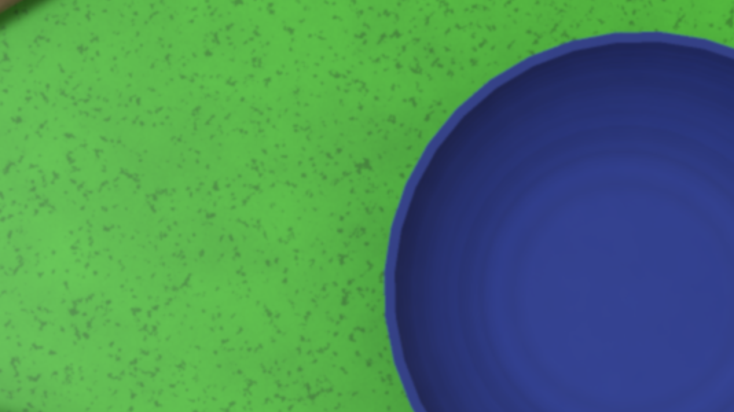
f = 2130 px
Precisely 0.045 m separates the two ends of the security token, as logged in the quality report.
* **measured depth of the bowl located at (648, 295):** 0.647 m
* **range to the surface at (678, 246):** 0.648 m
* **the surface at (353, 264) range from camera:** 0.647 m
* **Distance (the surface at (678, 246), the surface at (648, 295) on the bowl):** 0.018 m
